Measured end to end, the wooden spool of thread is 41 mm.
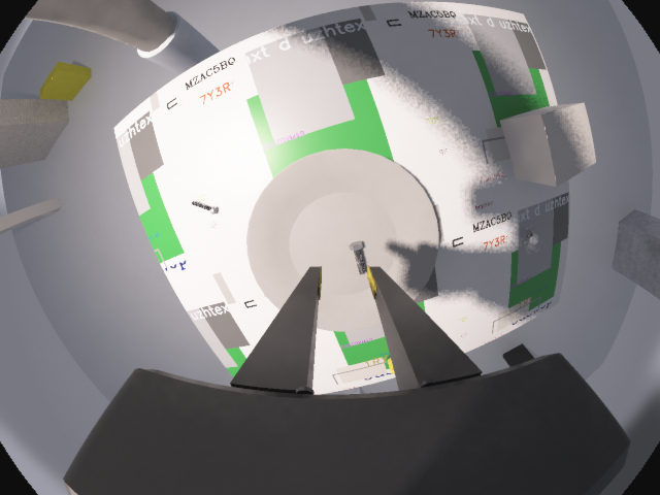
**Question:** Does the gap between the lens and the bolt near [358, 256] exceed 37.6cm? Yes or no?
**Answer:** No

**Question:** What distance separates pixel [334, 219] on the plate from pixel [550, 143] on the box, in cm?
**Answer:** Measured point to point, pixel [334, 219] on the plate and pixel [550, 143] on the box are 31.1cm apart.

